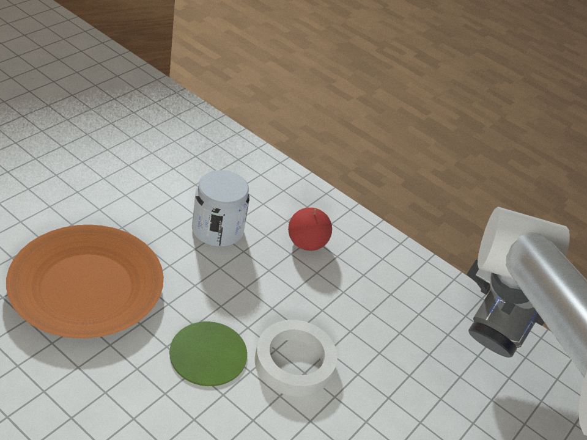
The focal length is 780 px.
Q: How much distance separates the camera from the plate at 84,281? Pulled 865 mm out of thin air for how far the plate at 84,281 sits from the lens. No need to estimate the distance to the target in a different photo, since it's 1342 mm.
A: It's roughly 1107 mm from the lens.
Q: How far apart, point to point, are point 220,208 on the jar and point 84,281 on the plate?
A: My estimate is 219 mm.
